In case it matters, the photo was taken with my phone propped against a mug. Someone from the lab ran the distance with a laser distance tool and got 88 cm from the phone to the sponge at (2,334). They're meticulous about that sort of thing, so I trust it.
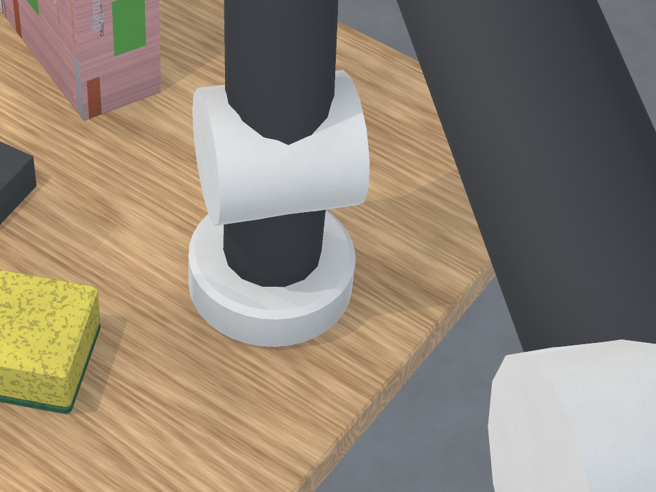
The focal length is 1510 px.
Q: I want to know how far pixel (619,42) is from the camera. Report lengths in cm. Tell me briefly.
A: 226 cm.
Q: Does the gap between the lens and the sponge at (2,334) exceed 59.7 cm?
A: Yes
